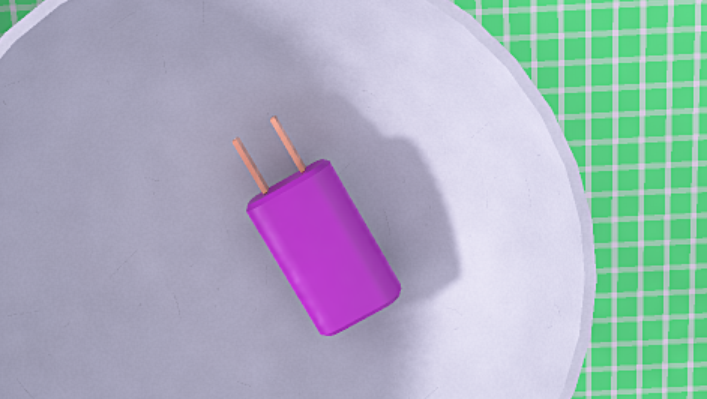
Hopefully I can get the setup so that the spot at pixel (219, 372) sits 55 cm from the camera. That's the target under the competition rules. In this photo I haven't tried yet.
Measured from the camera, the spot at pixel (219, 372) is 31 cm away.
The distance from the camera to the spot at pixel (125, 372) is 30 cm.
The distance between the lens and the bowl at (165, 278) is 31 cm.
